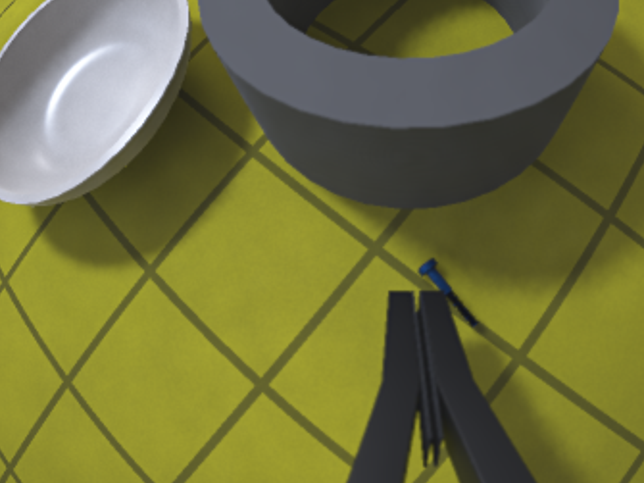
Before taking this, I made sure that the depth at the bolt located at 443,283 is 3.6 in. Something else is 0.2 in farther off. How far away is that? That comes to 3.8 in.
